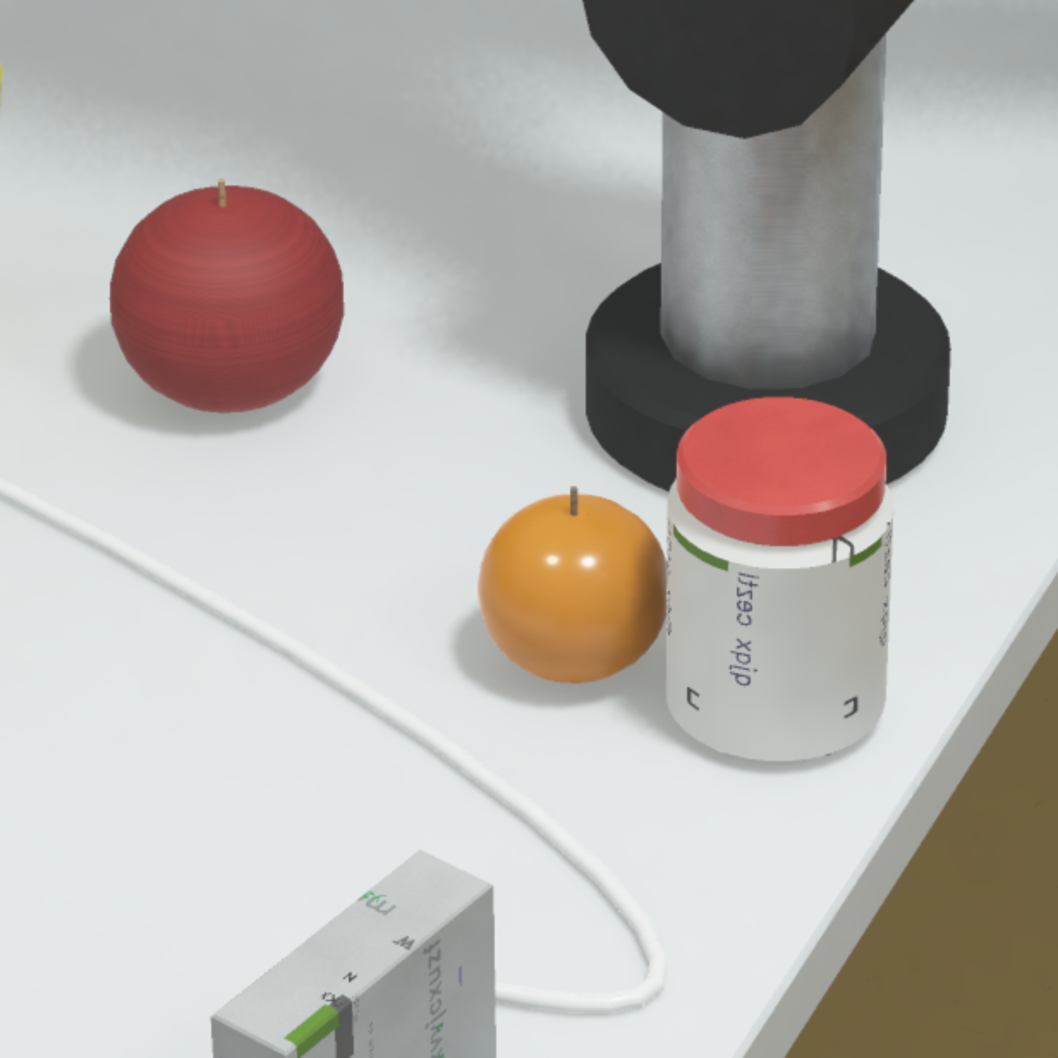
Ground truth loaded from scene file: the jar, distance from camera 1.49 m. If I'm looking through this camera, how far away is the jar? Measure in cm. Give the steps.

Distance from the camera ≈ 149.0 cm (given)
Answer: 149.0 cm
